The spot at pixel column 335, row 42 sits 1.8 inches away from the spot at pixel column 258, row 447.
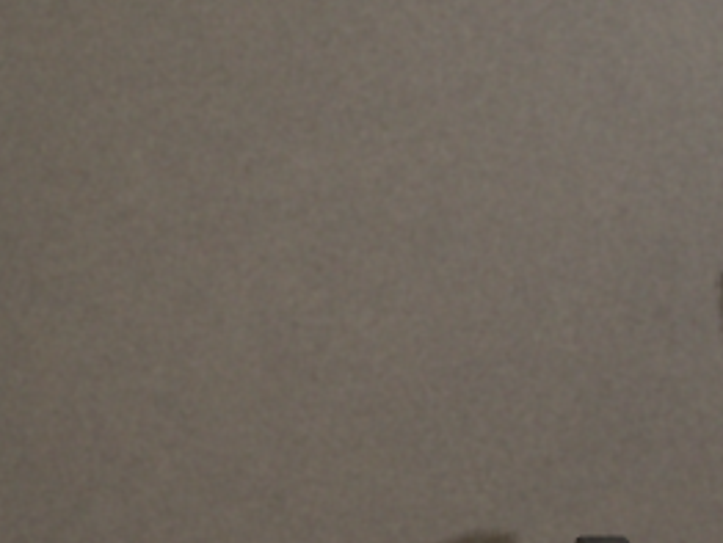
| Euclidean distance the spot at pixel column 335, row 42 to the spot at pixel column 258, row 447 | 1.8 inches |
